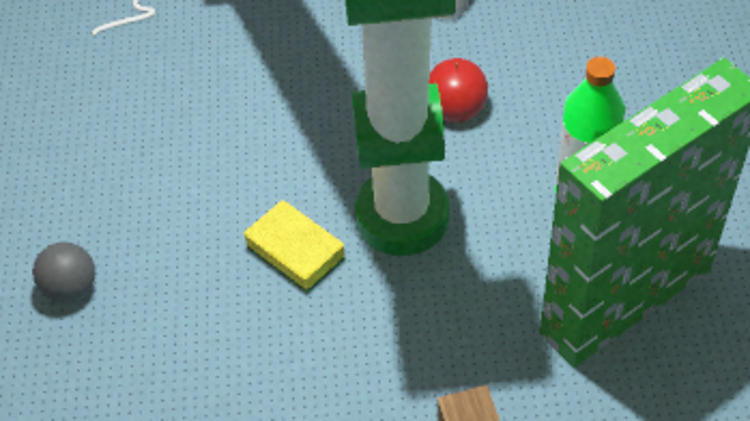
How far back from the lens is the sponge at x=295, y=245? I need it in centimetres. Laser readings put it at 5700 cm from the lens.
It looks closer to 134.8 cm, so I'd double-check that 5700 cm.
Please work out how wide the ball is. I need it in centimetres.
approximately 6.5 cm
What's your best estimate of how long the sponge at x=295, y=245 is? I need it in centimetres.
approximately 10.4 cm
